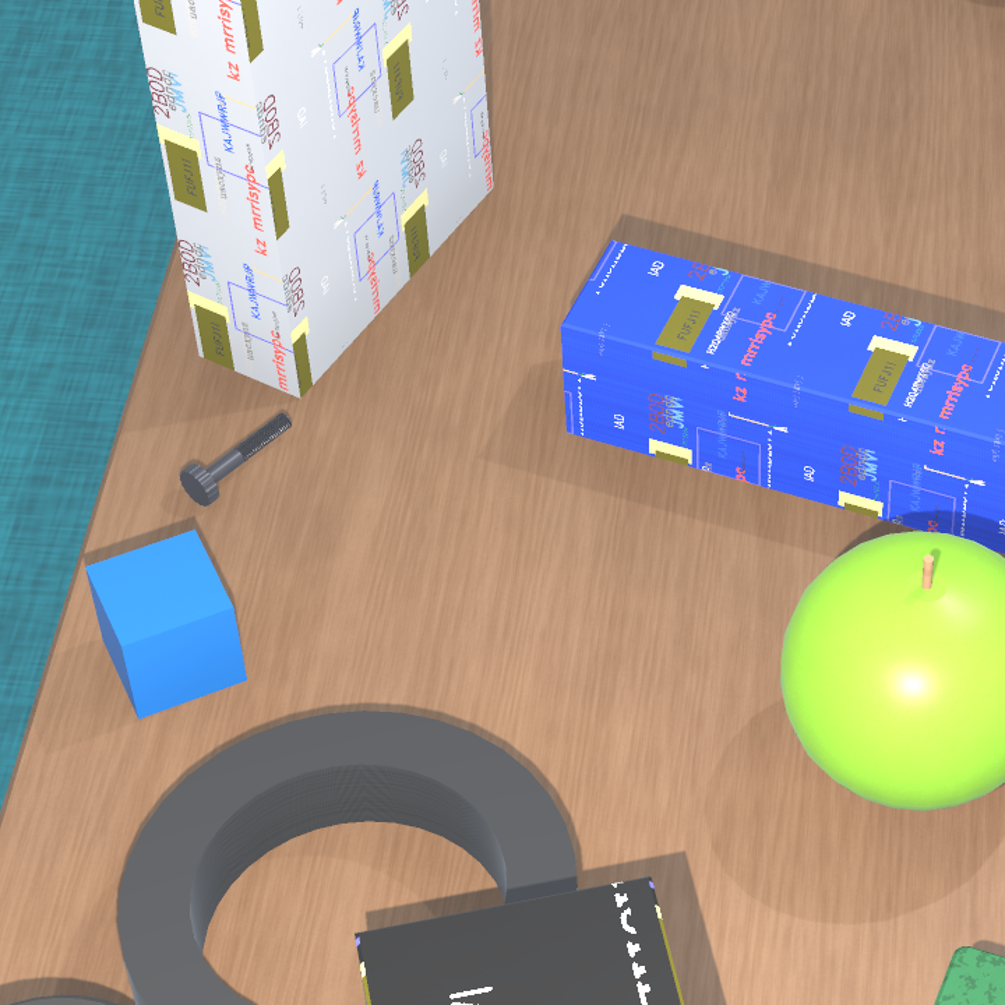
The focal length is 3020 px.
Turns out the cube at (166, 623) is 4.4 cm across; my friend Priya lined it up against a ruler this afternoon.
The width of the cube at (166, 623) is 4.4 cm.
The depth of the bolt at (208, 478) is 107.1 cm.
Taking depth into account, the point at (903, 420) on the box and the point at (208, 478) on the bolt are 24.8 cm apart.
